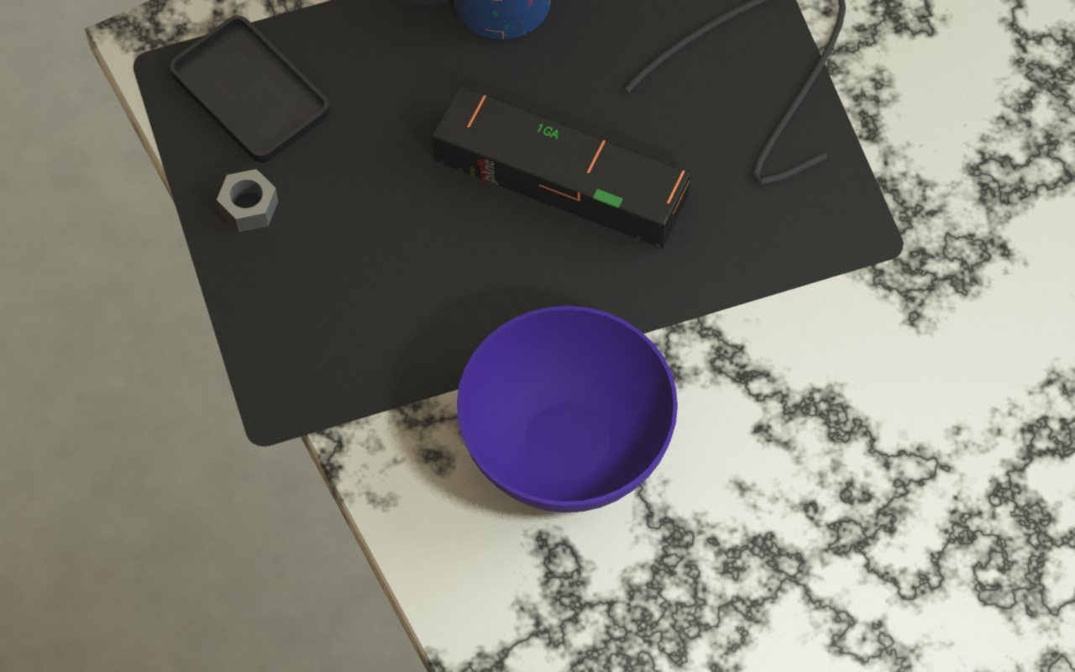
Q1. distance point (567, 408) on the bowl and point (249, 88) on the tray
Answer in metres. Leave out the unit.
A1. 0.36

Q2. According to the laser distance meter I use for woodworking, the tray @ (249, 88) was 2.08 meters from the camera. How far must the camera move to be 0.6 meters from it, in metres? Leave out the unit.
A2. 1.48

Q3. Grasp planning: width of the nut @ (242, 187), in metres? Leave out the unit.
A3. 0.04

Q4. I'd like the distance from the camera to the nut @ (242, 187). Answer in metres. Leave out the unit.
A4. 2.03

